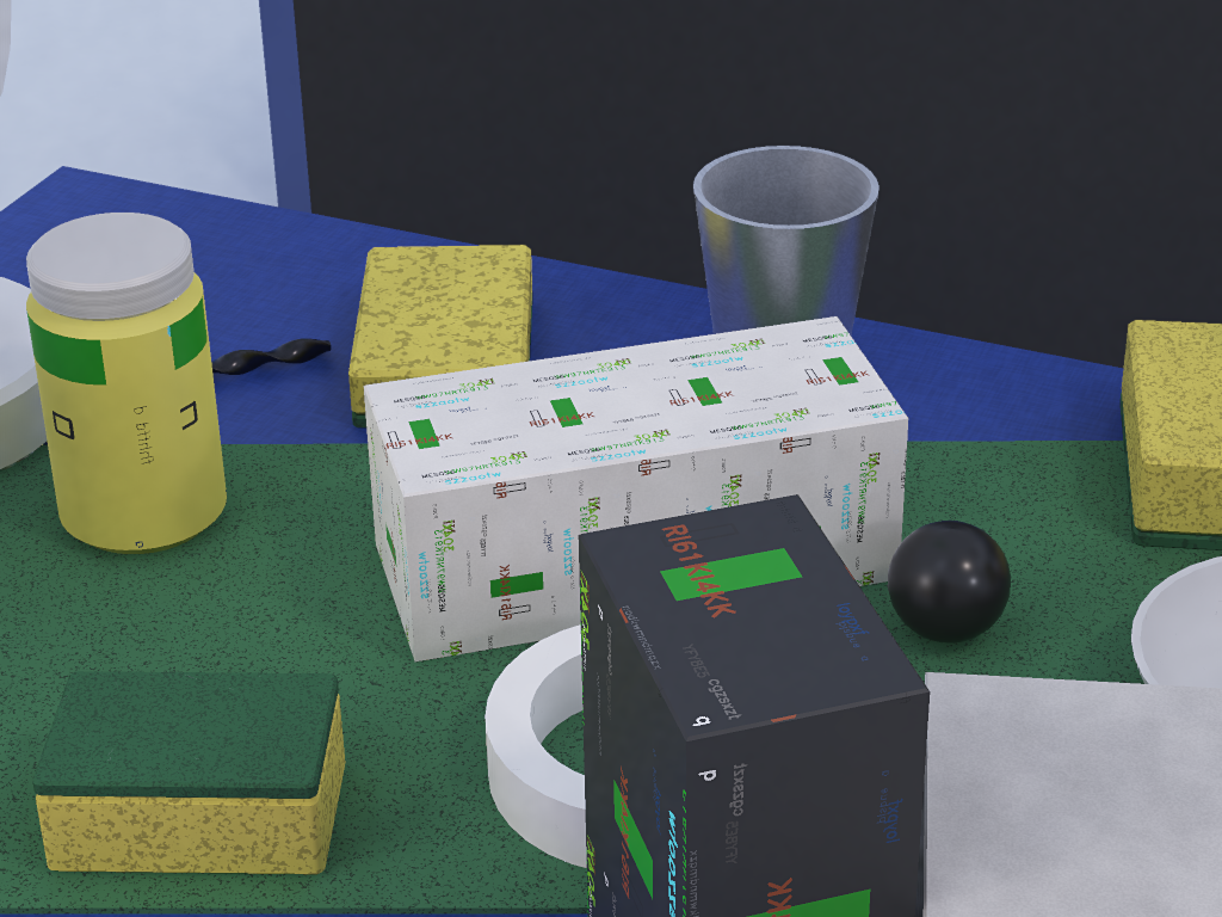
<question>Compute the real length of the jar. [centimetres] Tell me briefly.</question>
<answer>around 12.5 cm</answer>
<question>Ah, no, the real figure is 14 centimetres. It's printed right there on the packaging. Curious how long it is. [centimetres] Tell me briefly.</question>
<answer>You said it's 14 cm.</answer>
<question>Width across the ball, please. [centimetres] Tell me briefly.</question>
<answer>4.7 cm</answer>
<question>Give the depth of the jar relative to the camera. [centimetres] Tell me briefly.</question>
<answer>The camera is 100.6 cm from the jar.</answer>
